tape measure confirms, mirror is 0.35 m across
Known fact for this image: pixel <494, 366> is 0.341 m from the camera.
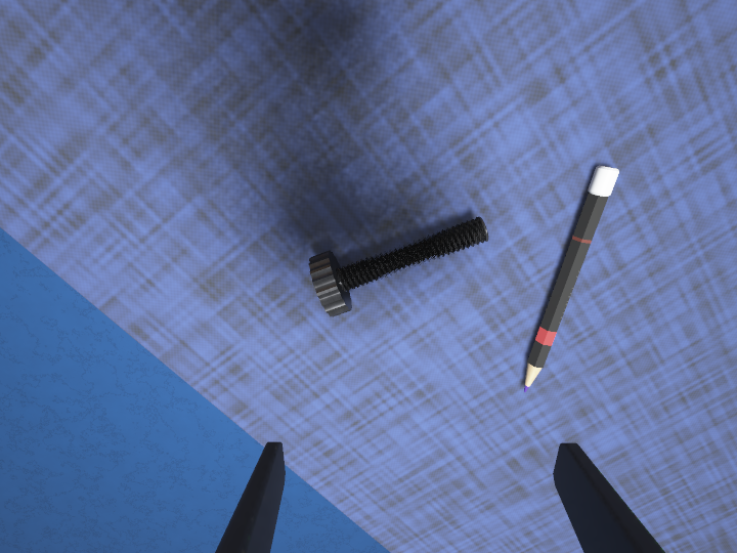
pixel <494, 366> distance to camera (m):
0.341
